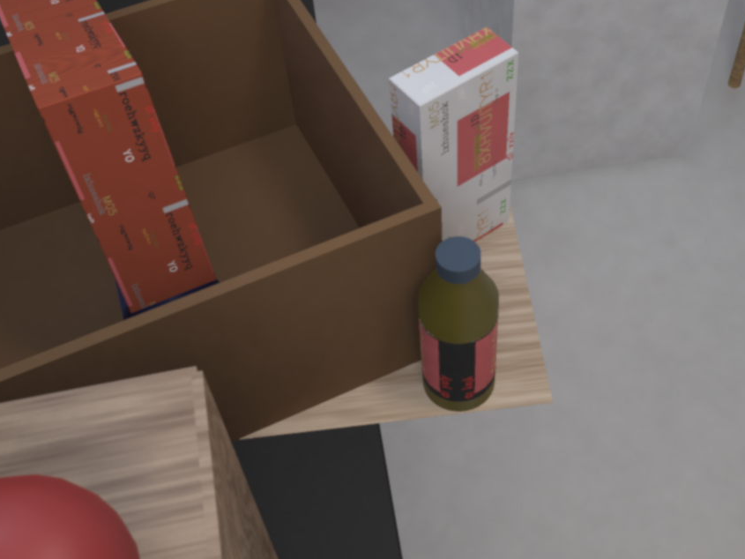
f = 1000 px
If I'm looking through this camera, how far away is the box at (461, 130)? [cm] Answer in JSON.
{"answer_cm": 74.2}
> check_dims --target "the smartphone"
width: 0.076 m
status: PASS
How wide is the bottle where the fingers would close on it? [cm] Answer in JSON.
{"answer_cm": 5.5}
